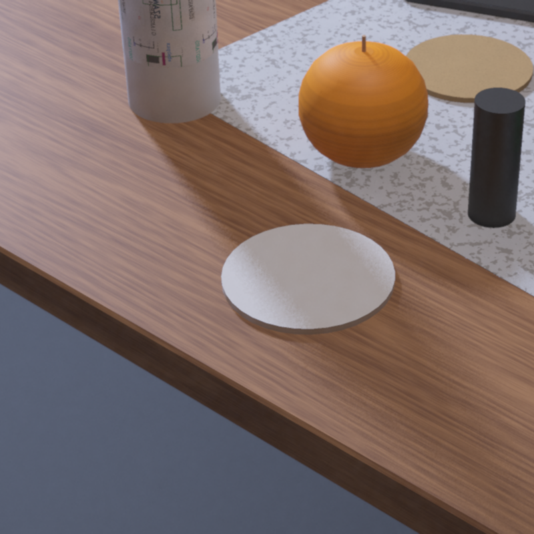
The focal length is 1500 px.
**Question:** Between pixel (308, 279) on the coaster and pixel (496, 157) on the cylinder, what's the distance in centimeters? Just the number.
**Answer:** 12.6

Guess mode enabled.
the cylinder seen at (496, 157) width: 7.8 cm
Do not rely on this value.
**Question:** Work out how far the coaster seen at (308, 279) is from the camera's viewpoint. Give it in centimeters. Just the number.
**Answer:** 81.8

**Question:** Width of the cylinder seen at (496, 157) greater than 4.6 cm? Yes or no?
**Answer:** No

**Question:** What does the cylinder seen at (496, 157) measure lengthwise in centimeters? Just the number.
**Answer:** 8.2

